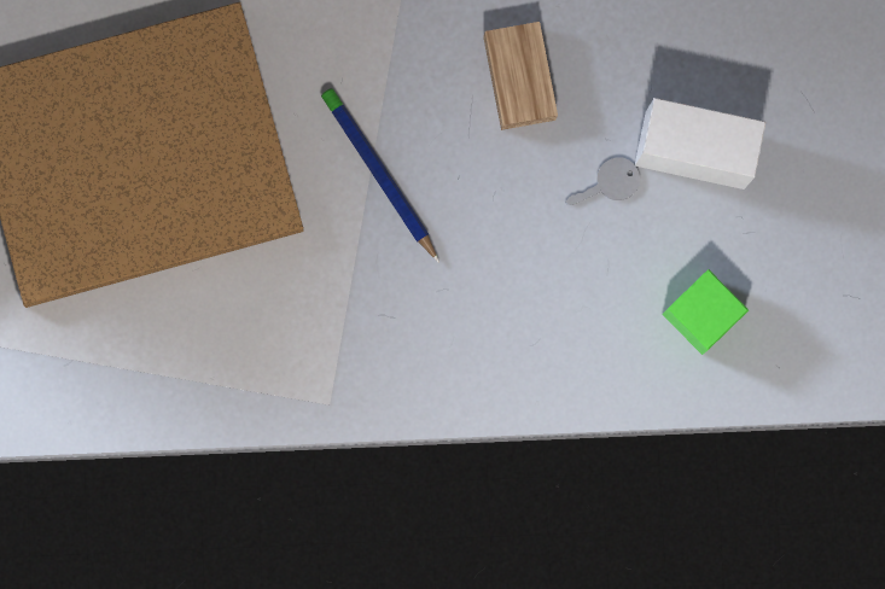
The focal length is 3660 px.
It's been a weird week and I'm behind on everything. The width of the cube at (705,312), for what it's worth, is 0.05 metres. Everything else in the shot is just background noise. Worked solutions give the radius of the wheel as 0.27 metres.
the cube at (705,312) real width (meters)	0.05
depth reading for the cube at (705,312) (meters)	2.86
